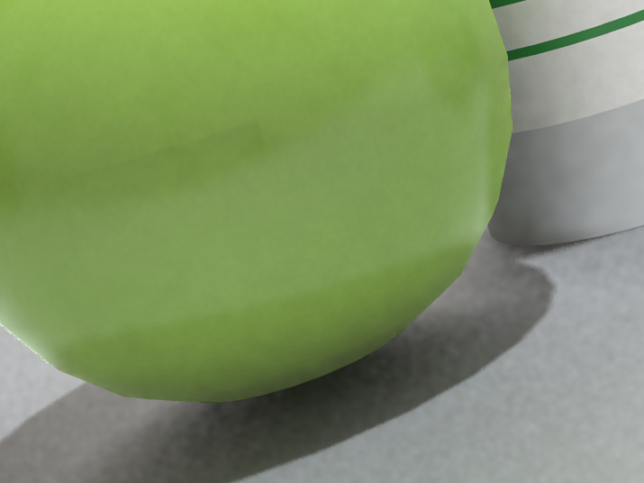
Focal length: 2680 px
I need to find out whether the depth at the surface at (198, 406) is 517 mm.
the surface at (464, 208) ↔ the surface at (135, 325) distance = 39 mm
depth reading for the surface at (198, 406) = 319 mm
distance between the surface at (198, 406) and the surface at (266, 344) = 30 mm
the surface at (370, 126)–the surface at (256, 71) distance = 14 mm
